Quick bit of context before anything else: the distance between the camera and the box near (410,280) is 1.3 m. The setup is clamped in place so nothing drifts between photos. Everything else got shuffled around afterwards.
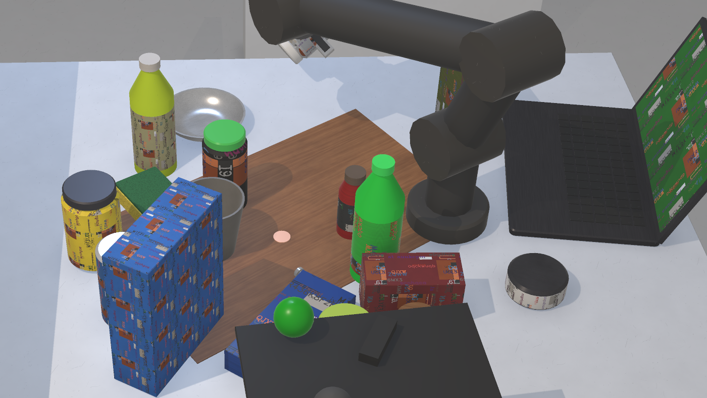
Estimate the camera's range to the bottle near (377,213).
The camera is 1.3 m from the bottle near (377,213).
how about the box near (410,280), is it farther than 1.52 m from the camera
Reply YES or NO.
NO
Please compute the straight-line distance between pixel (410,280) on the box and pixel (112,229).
It comes to 0.32 m.
